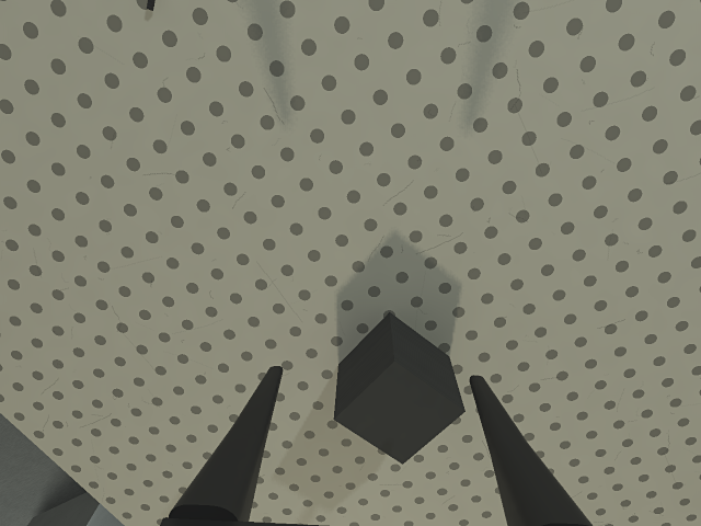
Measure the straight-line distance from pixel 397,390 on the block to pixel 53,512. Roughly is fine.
Just about 186cm.

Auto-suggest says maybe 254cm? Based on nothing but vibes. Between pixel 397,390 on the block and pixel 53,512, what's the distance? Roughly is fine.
About 186cm.

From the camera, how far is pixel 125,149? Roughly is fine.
I'd estimate 24cm.

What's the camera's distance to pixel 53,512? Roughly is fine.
It's 156cm away.

